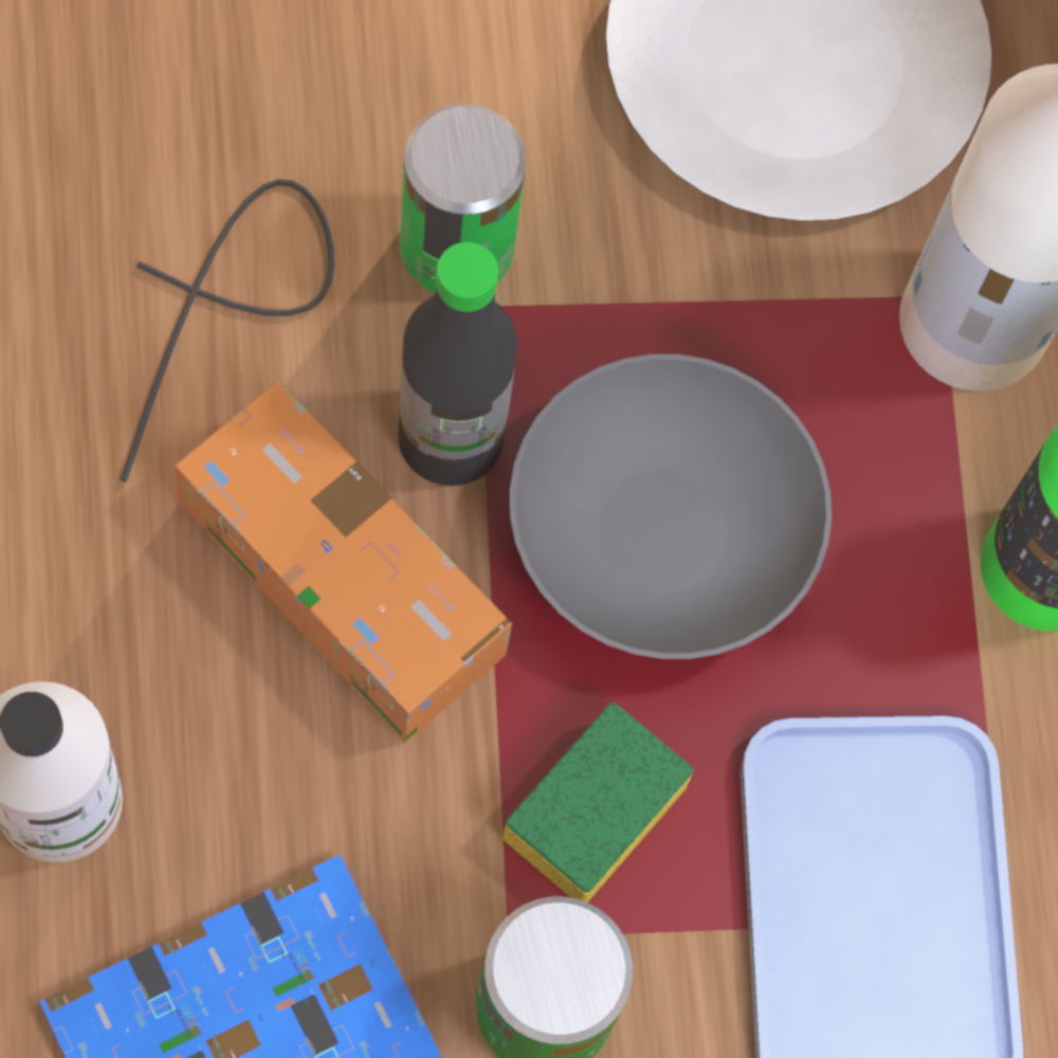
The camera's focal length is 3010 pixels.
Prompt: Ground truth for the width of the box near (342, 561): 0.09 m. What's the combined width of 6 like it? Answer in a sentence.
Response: Going by the figure you gave, it's 0.54 m.

